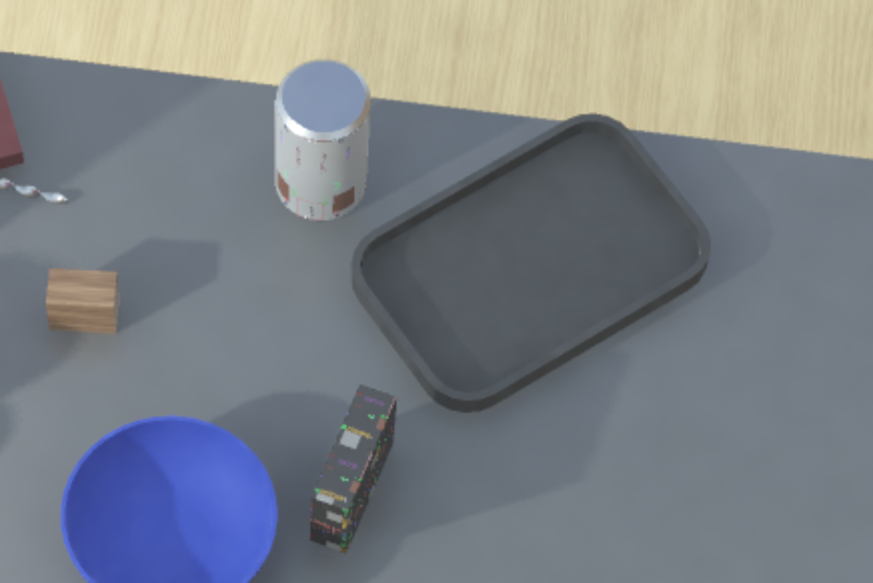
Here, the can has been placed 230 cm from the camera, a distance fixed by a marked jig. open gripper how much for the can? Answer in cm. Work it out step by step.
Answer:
Distance ≈ 230.0 cm (given)
Edges: (278, 138), (368, 140)
Span in pixels = sqrt((368 - 278)^2 + (140 - 138)^2) = 90 px
Focal length ≈ 3280 px
Physical span = distance * span in pixels / focal length = 230.0 * 90 / 3280 = 6.3 cm
